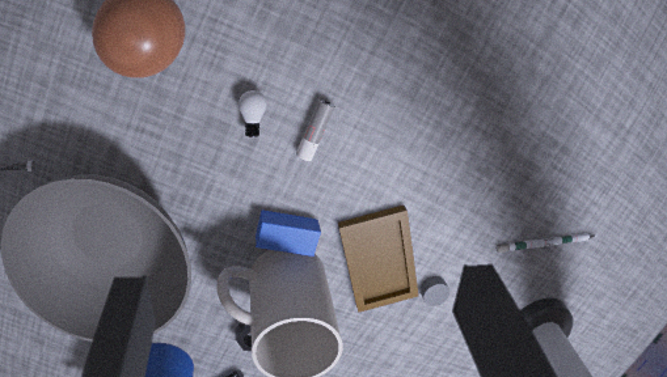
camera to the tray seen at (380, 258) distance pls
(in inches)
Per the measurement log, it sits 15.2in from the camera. 15.2in
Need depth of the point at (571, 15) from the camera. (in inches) Around 12.8in
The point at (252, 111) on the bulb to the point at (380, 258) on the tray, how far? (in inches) Around 6.1in
